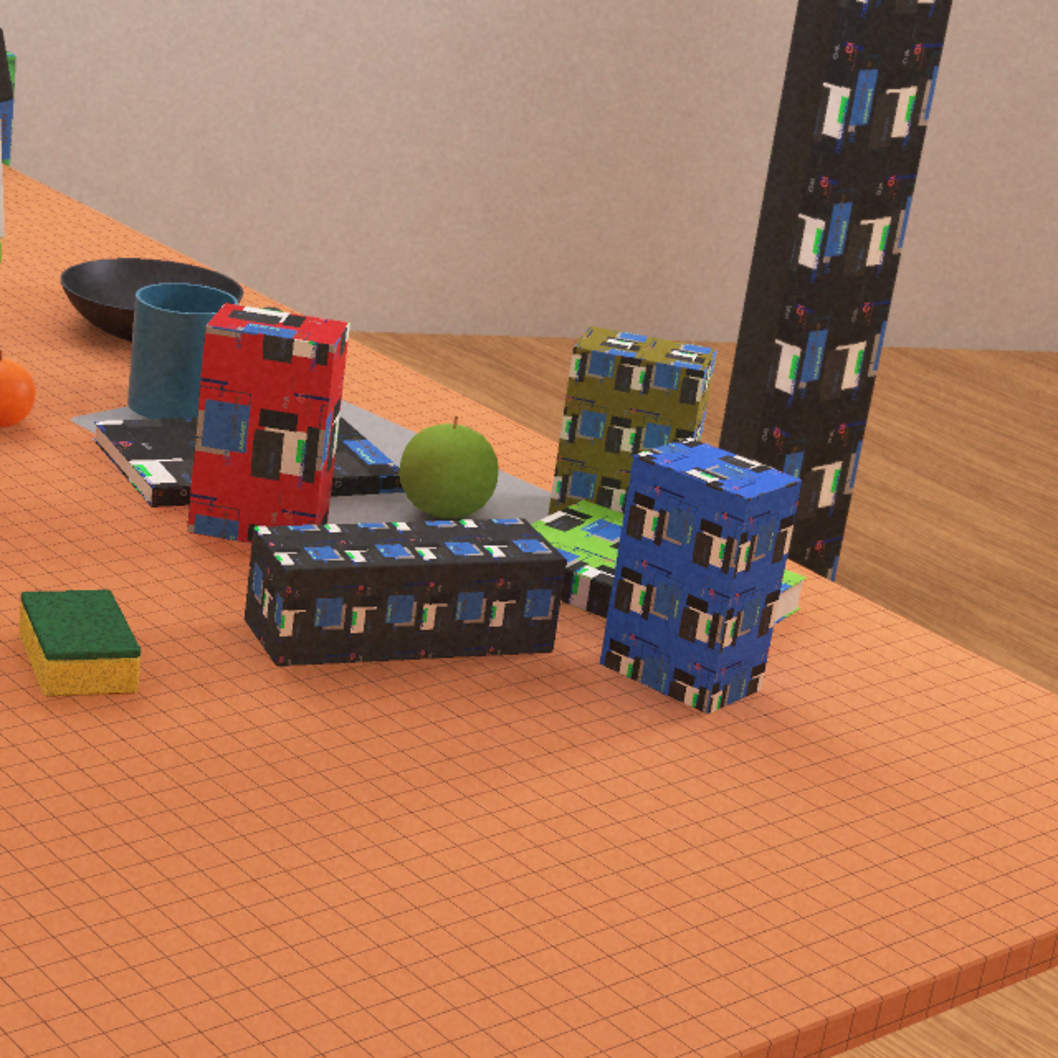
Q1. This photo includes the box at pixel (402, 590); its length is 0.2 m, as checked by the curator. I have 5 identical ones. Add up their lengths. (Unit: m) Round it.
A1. 1 m.

